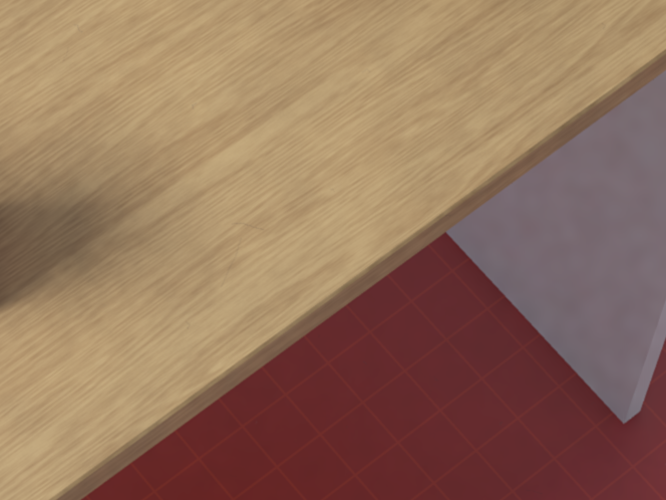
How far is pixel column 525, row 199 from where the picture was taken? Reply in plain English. Maybe 2.13 metres.
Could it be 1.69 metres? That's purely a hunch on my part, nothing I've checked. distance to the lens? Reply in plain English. 2.13 metres or so.
